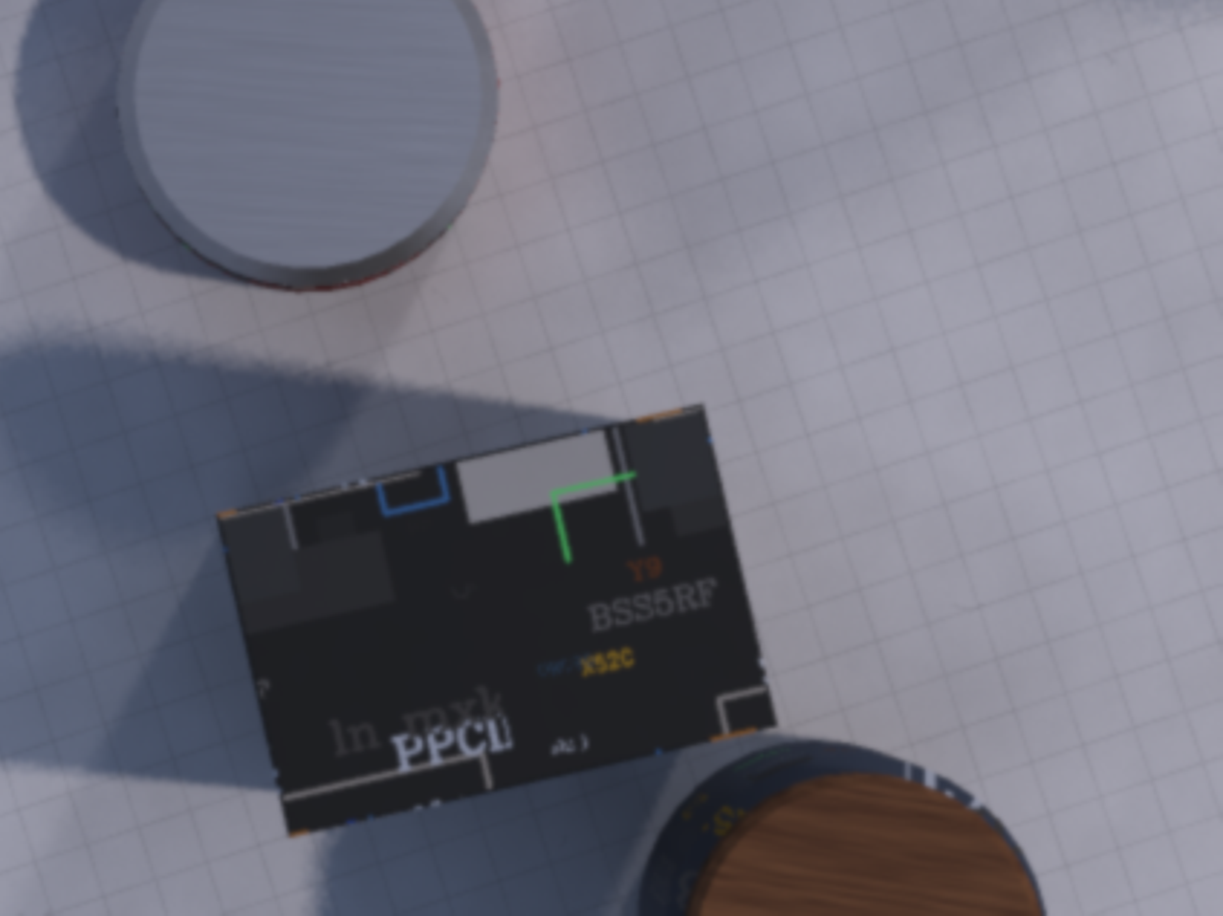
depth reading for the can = 1.096 meters
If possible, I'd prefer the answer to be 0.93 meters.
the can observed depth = 1.096 meters
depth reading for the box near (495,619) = 0.954 meters
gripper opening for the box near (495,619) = 0.064 meters
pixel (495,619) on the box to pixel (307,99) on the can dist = 0.179 meters
